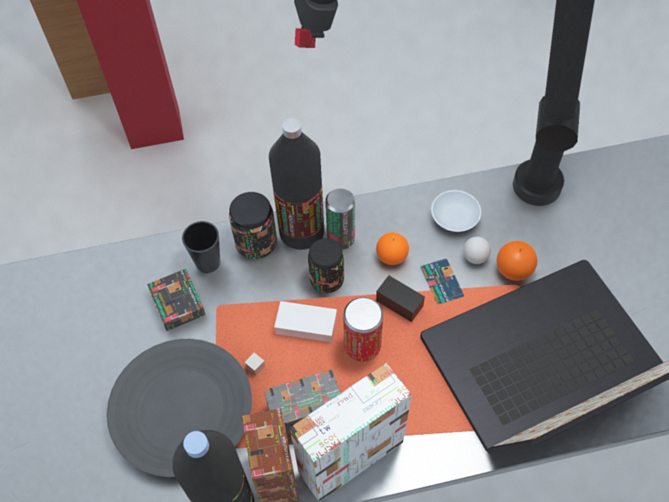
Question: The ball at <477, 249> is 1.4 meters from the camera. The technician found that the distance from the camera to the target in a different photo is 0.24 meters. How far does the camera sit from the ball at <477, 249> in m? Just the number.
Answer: 1.4

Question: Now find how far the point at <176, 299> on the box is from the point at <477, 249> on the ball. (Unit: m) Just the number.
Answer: 0.5

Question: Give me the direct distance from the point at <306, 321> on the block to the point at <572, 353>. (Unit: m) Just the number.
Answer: 0.4

